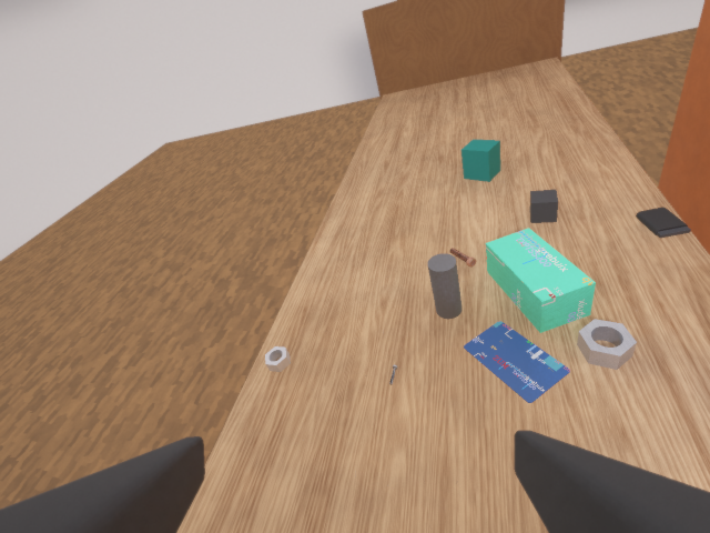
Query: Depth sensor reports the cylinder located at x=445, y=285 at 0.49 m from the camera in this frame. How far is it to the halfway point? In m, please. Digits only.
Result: 0.245
